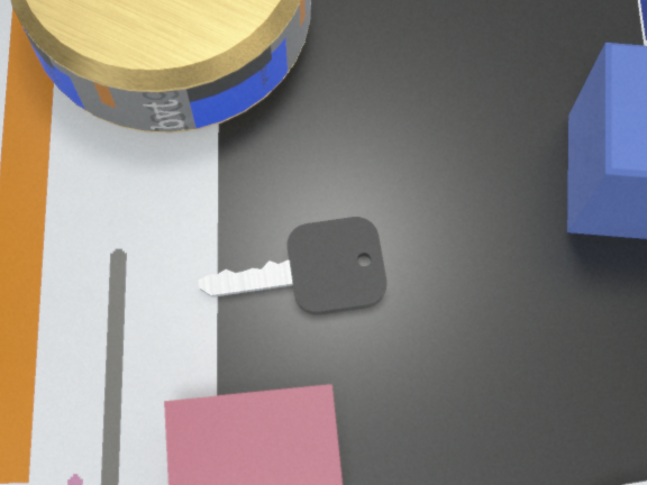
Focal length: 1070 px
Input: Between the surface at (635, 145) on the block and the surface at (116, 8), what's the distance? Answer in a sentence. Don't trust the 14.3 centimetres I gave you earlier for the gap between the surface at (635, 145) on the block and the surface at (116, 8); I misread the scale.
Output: Going straight from the surface at (635, 145) on the block to the surface at (116, 8) covers 14.1 centimetres.
